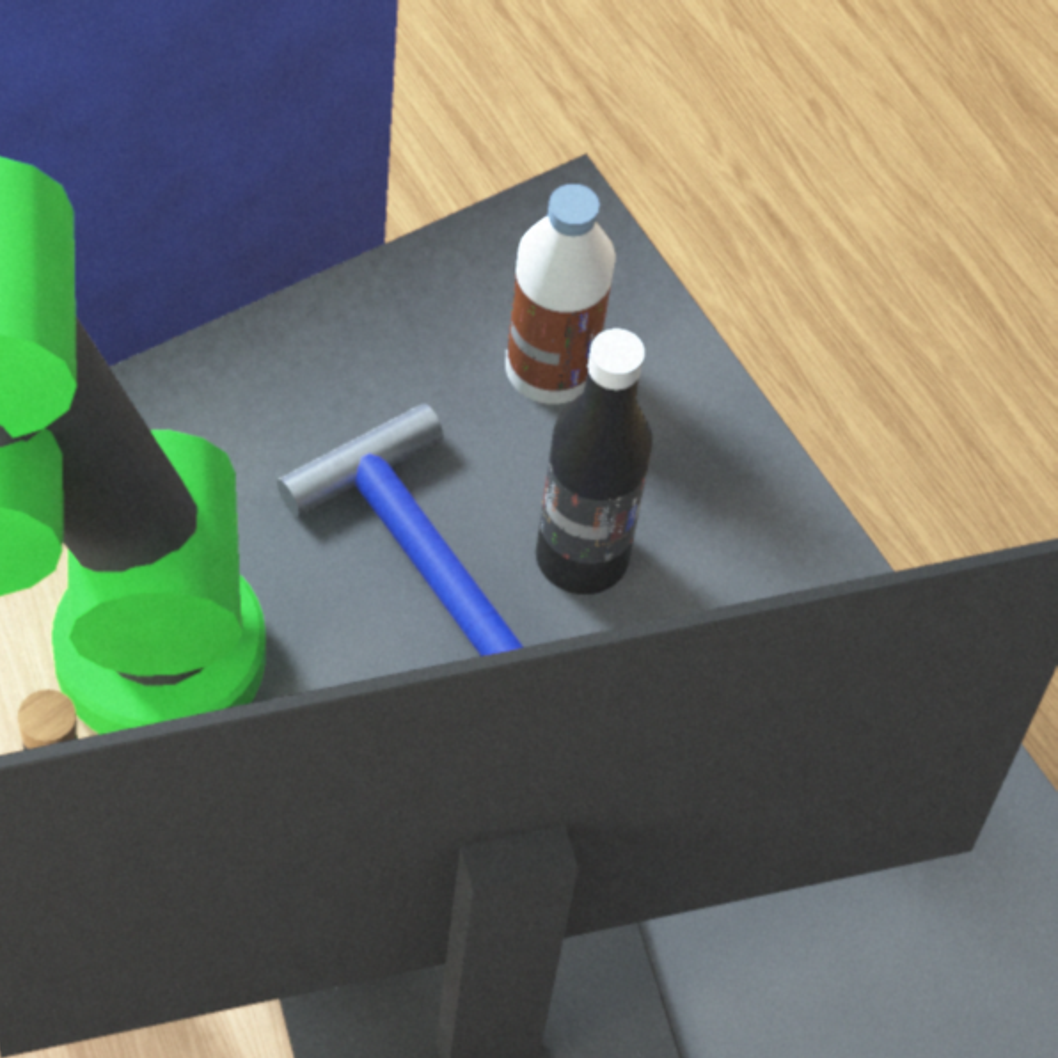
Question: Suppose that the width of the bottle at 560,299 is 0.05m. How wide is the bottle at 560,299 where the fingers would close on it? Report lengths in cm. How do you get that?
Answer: Actual span ≈ 5.0 cm (as stated)
So the width is 5.0 cm.
